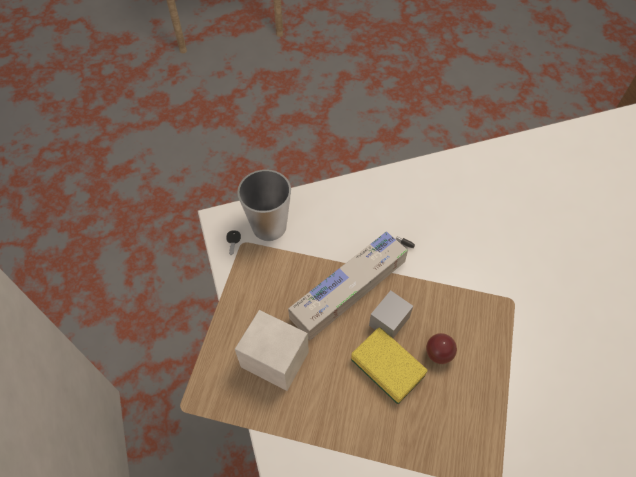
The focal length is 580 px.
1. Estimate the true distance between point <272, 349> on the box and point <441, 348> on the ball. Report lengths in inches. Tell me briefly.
Somewhere around 9.1 inches.
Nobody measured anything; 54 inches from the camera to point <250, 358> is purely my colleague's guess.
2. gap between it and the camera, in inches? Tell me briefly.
That's 30.2 inches.
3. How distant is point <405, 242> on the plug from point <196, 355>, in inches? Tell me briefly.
Straight line: 34 inches.
